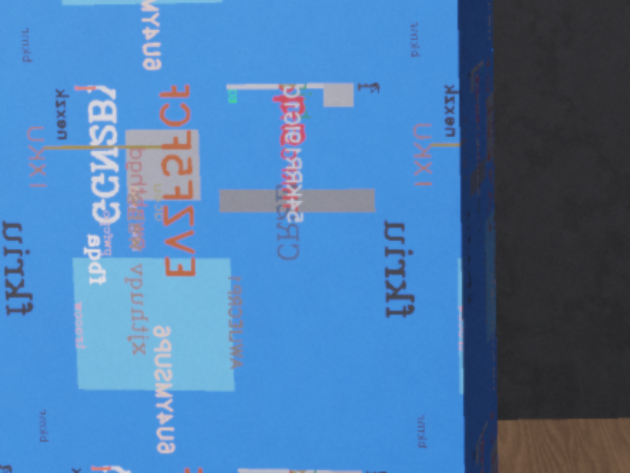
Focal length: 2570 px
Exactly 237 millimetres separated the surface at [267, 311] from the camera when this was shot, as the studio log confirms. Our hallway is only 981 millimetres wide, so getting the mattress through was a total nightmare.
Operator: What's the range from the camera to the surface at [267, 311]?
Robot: 237 millimetres
